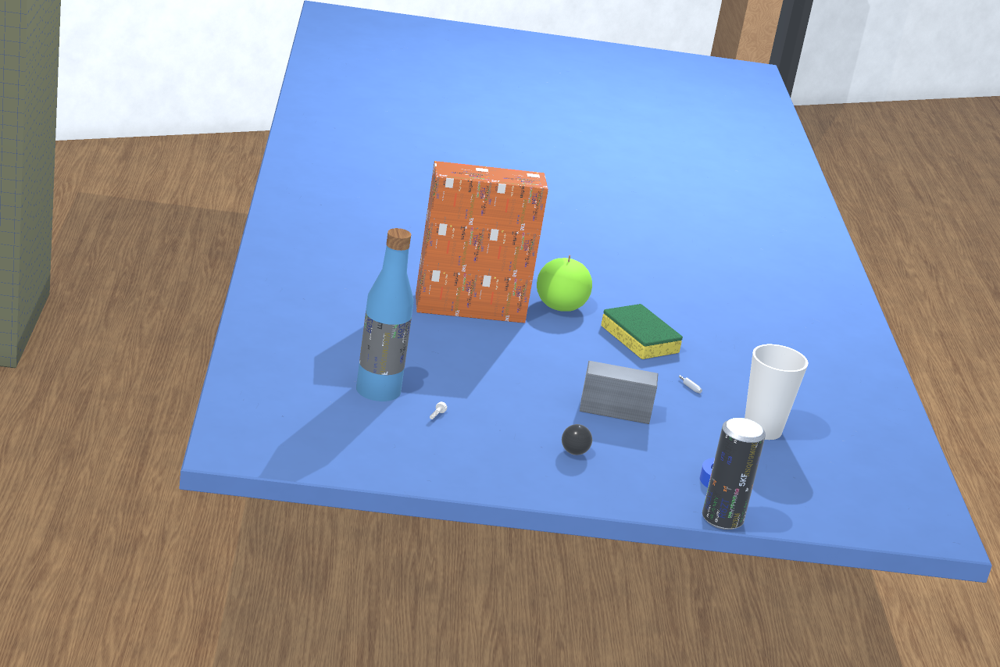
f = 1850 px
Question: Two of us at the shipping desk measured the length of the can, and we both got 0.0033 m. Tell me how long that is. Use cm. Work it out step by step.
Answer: 0.0033 m can't be right, so I'll go by the picture.
Depth: about 225.8 cm
Edges: (720, 528), (746, 419)
Apparent size = sqrt((746 - 720)^2 + (528 - 419)^2) = 112 px
Physical size = depth * apparent size / focal length = 225.8 * 112 / 1850 = 13.7 cm
